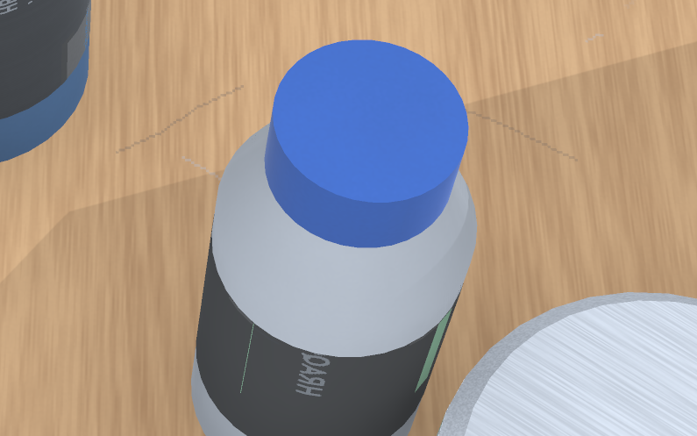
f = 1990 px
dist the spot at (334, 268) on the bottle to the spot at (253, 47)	0.12 m.
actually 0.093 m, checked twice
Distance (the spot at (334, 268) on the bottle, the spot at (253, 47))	0.093 m.
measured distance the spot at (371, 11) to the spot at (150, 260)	0.061 m.
